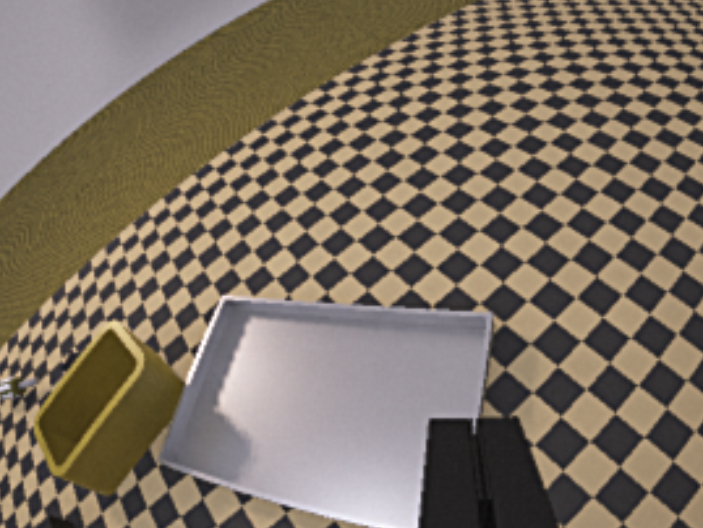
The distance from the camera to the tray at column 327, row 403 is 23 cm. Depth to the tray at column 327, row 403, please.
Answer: 23 cm.
